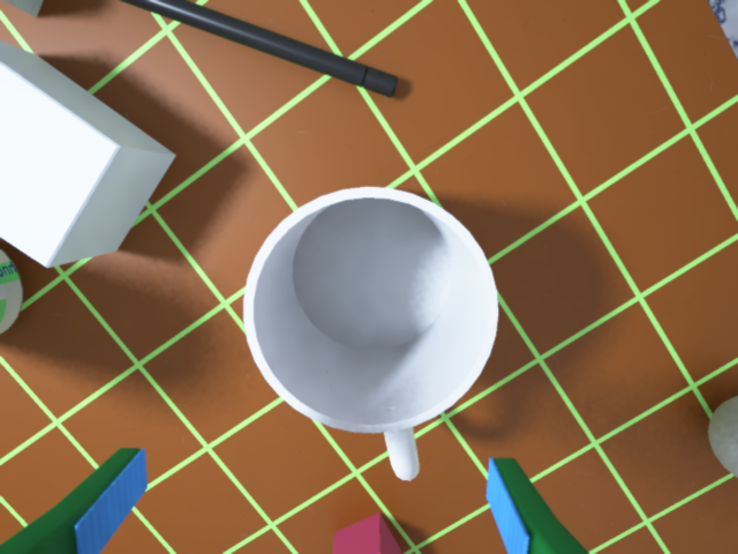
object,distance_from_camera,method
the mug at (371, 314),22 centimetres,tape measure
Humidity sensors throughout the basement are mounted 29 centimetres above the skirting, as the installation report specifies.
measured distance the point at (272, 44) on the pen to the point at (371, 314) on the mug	12.6 centimetres.
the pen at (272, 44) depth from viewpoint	19.2 centimetres.
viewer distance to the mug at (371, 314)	22 centimetres.
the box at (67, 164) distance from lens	16.5 centimetres.
